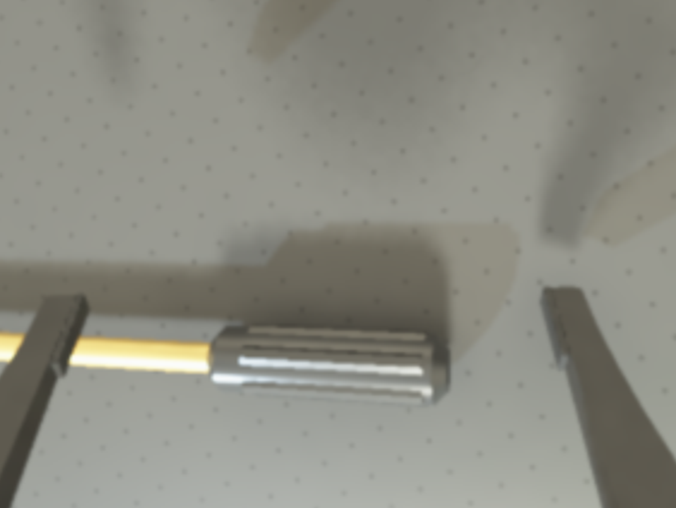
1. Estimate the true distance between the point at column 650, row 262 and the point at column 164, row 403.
0.13 metres.
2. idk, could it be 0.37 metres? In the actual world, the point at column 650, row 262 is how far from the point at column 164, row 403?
0.13 metres.
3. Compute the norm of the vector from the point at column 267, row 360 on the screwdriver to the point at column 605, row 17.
0.11 metres.
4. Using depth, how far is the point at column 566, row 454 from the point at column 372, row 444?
0.05 metres.
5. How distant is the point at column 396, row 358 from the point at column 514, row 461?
0.04 metres.
